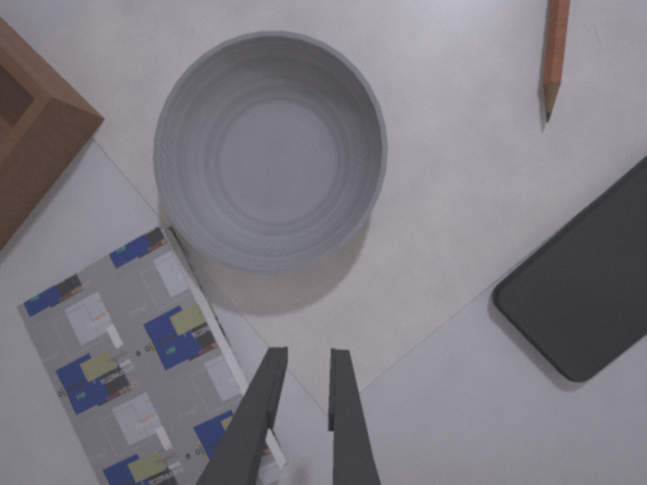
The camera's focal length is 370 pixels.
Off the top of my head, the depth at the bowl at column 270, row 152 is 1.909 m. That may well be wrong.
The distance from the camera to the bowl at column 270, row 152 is 0.235 m.
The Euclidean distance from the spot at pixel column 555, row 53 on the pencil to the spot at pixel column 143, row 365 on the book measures 0.311 m.
